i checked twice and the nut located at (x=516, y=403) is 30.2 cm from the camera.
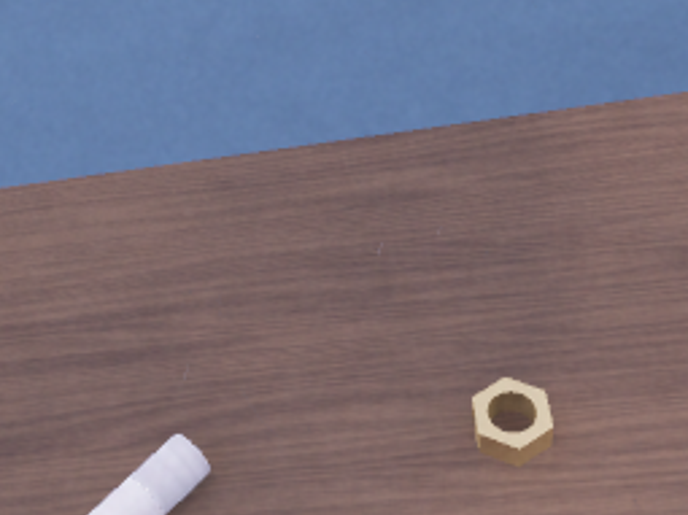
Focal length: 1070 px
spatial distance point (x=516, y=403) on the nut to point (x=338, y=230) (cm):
8.6
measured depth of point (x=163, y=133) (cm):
136.3
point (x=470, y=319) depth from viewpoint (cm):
32.7
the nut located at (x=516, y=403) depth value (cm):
30.2
